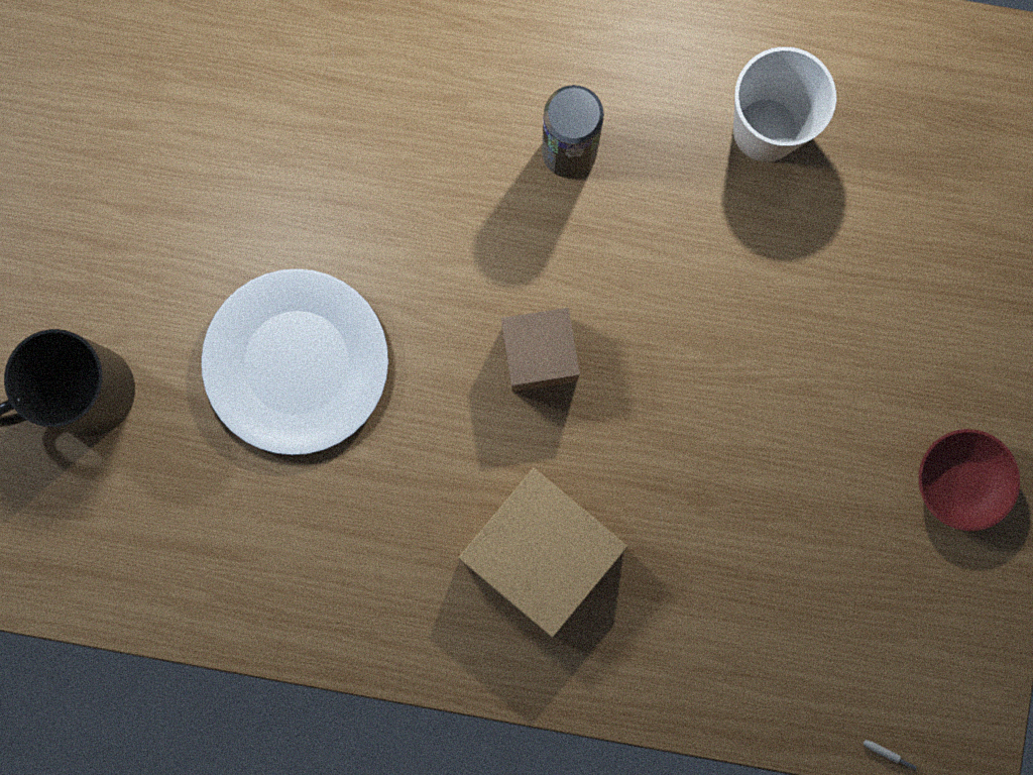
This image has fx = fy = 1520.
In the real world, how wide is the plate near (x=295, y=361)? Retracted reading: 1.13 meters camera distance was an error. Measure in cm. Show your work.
Distance from the camera: about 142.6 cm
Edges: (202, 361), (386, 361)
Apparent size = 386 - 202 = 184 px
Physical size = distance from the camera * apparent size / focal length = 142.6 * 184 / 1520 = 17.3 cm
